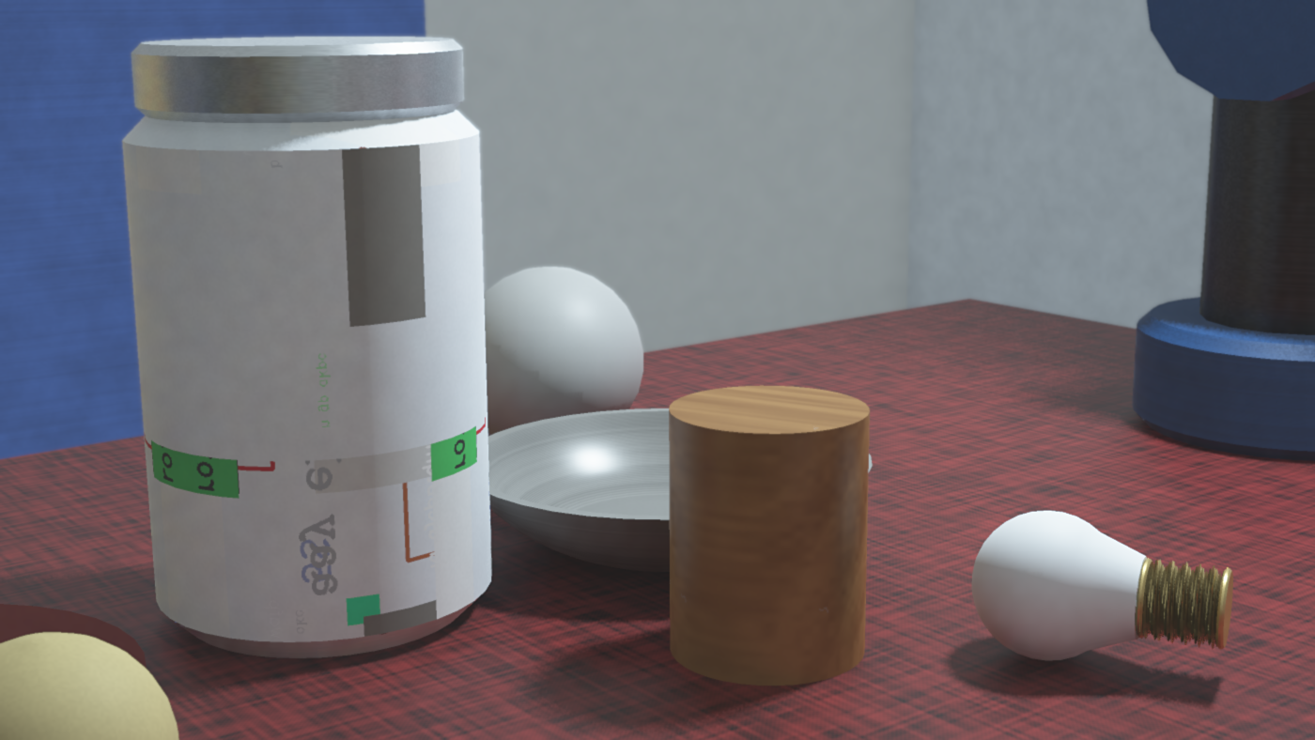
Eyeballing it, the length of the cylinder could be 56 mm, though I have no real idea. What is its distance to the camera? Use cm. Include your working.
Physical size: about 6.4 cm
Edge pixels: (769, 386), (769, 685)
Size in pixels = 685 - 386 = 299 px
Focal length: about 1720 px
Depth = focal length * physical size / size in pixels = 1720 * 6.4 / 299 = 36.8 cm
